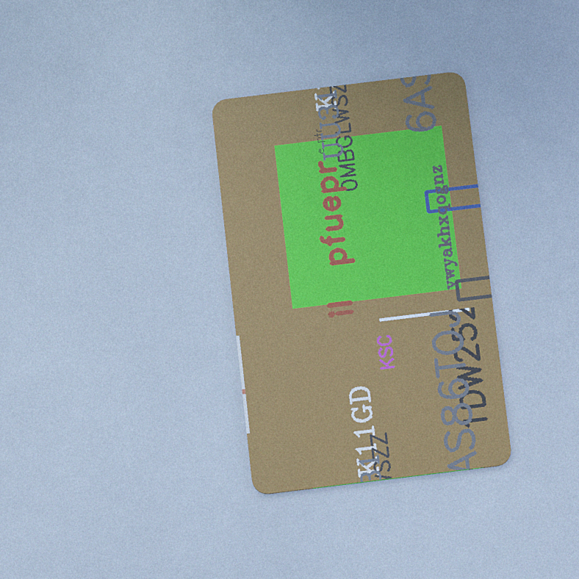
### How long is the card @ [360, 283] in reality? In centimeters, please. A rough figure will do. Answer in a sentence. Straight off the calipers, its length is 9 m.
I think there's been a mix-up: it looks like 9 centimetres, not 9 m.

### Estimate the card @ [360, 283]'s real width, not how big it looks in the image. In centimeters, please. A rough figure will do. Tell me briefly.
Roughly 5 centimetres.

